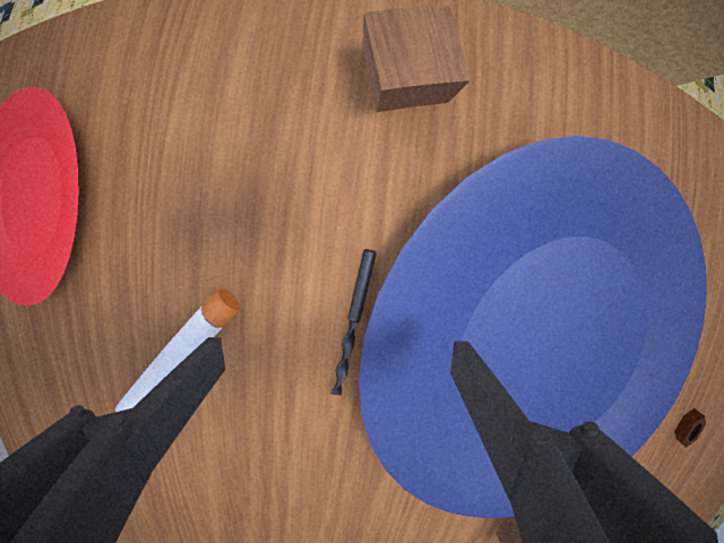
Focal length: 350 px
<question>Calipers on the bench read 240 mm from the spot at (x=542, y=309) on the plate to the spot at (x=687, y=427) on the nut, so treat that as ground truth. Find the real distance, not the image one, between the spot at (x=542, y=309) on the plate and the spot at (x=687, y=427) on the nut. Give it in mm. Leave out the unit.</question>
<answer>240</answer>
